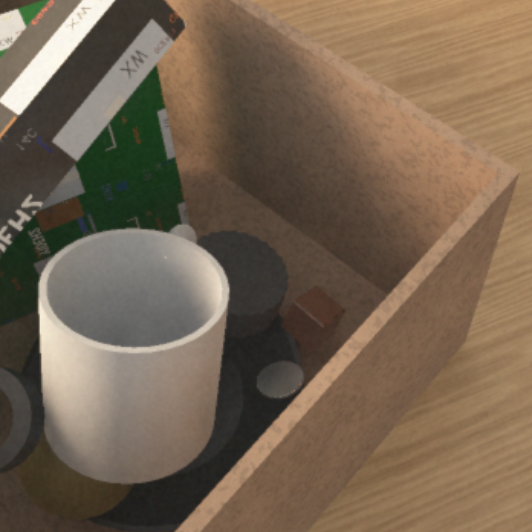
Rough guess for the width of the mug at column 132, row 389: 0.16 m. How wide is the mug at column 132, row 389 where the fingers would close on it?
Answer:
0.073 m.
